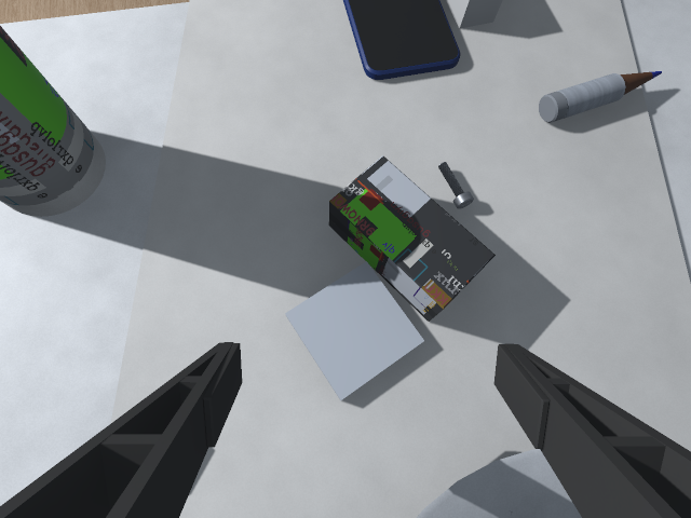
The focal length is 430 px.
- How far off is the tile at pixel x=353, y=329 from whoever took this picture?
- 9.2 inches
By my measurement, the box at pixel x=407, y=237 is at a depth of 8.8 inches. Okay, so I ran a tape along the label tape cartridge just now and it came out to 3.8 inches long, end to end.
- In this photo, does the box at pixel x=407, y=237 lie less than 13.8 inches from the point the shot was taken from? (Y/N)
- Y
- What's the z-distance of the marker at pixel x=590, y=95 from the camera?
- 11 inches
